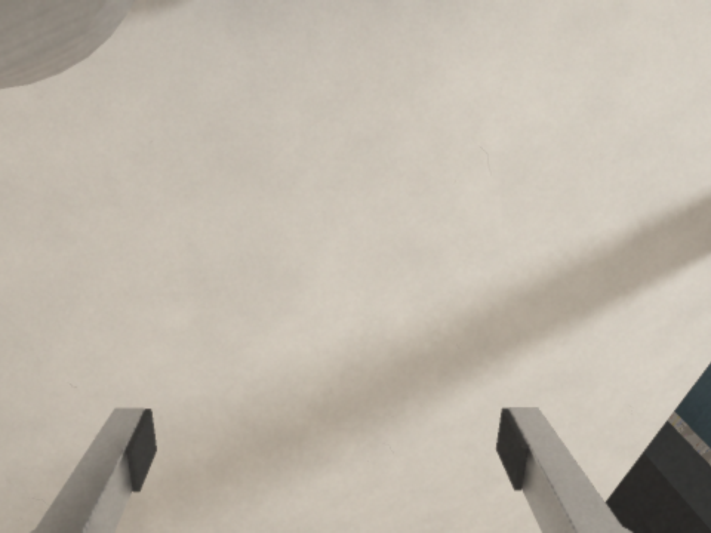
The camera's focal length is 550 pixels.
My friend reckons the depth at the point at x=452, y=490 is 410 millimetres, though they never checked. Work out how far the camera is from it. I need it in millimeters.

491 millimetres

